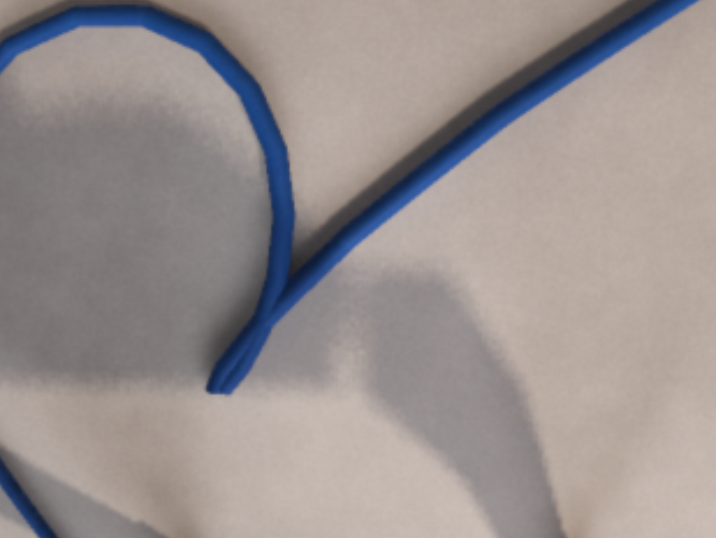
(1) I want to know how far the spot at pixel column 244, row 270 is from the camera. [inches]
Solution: 4.9 inches
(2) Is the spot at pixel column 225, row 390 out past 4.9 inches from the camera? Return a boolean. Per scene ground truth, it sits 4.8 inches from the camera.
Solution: false
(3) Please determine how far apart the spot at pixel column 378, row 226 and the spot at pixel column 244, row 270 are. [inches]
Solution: 1 inch
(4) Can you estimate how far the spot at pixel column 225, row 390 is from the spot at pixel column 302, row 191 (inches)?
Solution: 1.6 inches
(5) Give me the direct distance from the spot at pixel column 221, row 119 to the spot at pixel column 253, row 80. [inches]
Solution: 0.4 inches
